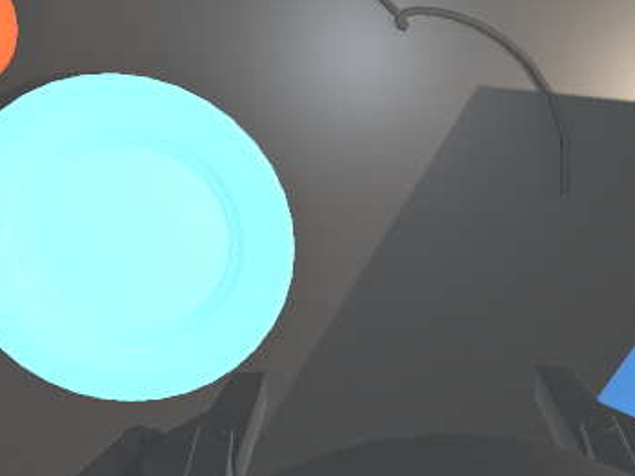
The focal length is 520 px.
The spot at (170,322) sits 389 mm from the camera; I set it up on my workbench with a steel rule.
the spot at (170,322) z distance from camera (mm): 389
